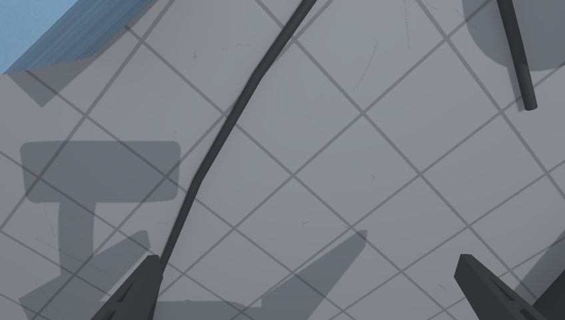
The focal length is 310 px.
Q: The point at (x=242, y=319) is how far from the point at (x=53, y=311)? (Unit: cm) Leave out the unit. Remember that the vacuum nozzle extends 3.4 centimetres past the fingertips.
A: 10.9
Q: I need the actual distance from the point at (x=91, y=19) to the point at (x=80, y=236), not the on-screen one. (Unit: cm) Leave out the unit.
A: 11.4
